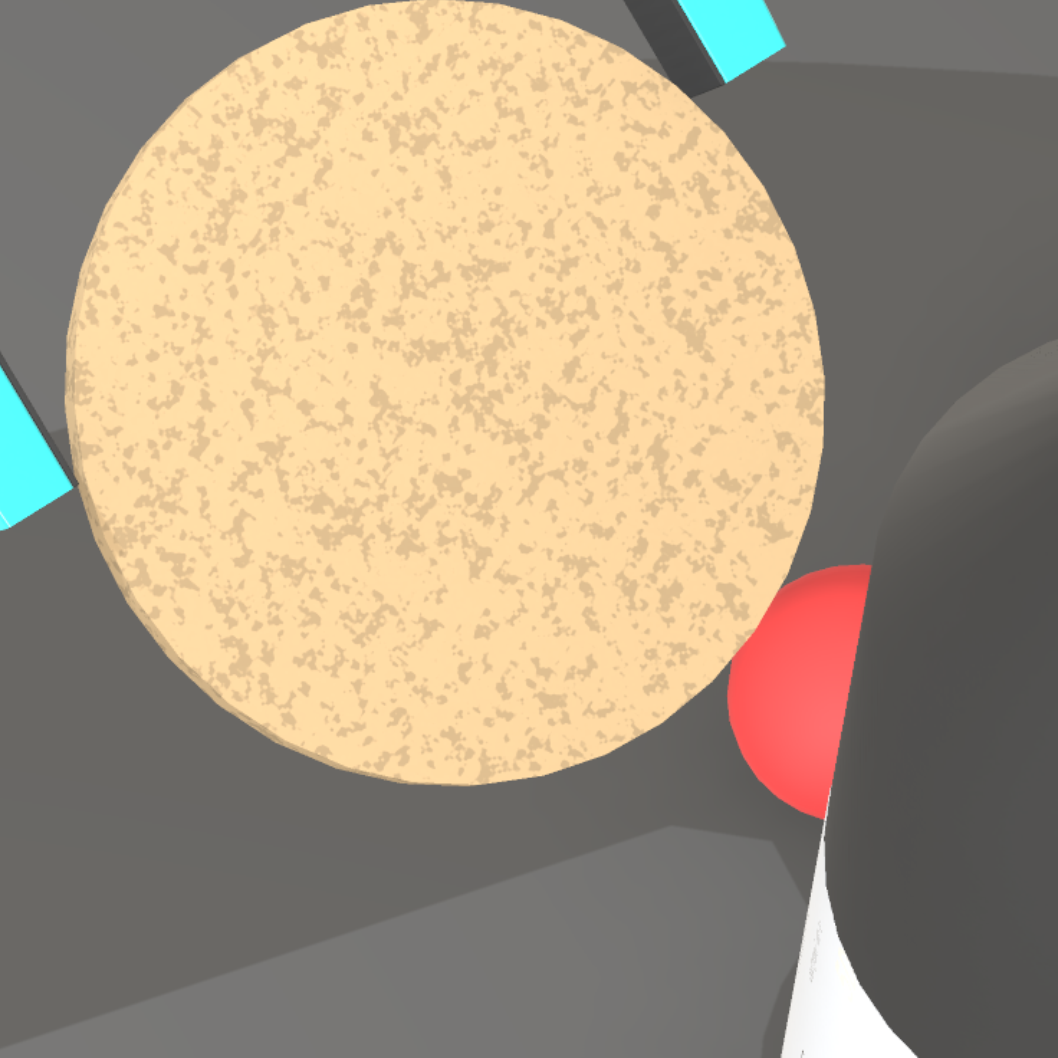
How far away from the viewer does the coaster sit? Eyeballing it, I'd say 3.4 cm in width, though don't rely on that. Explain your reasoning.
Real size ≈ 8.7 cm
Edges: (110, 566), (781, 221)
Size in pixels = √((781 − 110)² + (566 − 221)²) = 754 px
Focal length ≈ 6630 px
Distance from the camera = focal length × real size ÷ size in pixels = 6630 × 8.7 ÷ 754 = 76.5 cm
